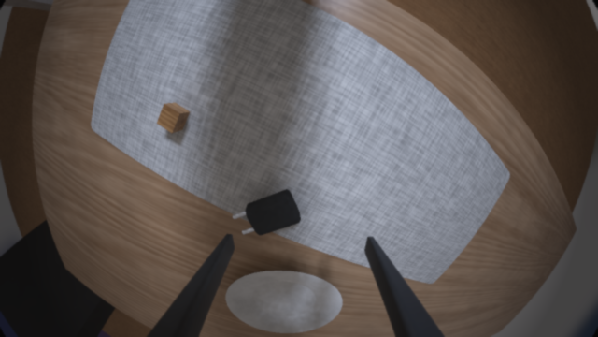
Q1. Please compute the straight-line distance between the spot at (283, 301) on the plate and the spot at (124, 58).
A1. 352 millimeters

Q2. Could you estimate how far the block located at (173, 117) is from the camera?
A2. 151 millimeters

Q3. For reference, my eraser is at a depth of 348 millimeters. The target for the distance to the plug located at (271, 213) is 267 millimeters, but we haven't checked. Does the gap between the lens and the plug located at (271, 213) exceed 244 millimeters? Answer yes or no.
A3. no

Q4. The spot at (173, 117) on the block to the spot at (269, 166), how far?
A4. 95 millimeters

